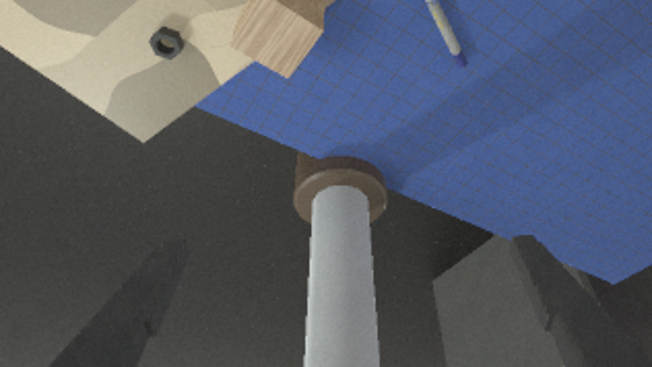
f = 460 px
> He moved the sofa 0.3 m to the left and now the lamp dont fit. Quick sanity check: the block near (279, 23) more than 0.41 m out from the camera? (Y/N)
N
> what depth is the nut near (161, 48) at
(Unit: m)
The camera depth at the nut near (161, 48) is 0.34 m.
